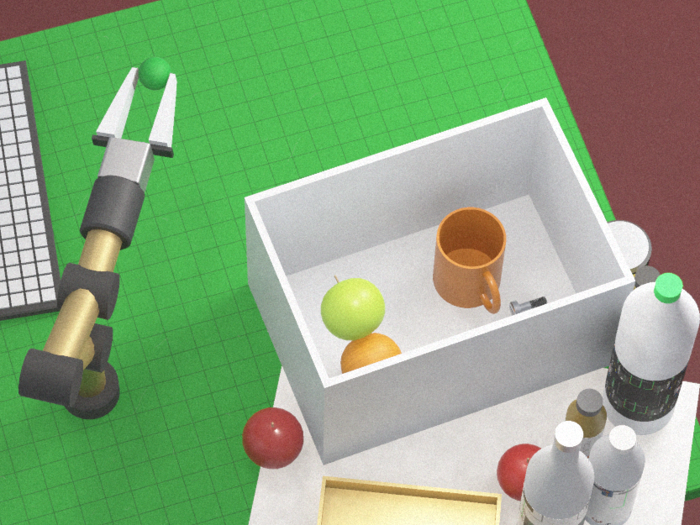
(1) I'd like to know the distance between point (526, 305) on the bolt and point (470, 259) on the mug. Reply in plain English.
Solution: Straight-line distance, point (526, 305) on the bolt to point (470, 259) on the mug: 0.3 feet.
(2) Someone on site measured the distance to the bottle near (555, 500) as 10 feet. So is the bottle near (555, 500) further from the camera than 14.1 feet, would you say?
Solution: No.
